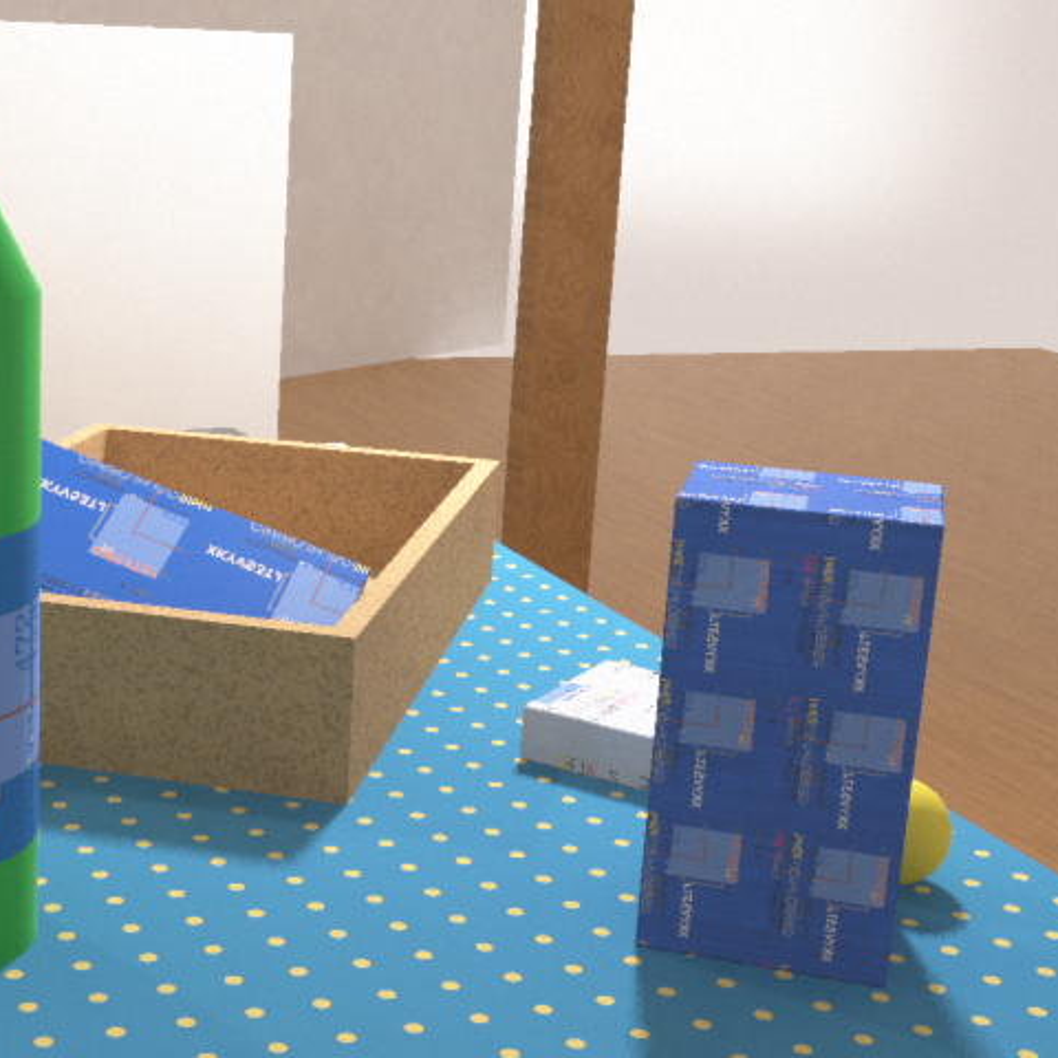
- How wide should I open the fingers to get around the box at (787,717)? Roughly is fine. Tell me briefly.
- It measures about 9 cm.
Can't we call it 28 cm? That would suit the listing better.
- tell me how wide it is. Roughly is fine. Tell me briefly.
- It measures about 9 cm.
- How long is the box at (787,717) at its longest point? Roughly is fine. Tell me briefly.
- I'd put the box at (787,717) at 18 cm.
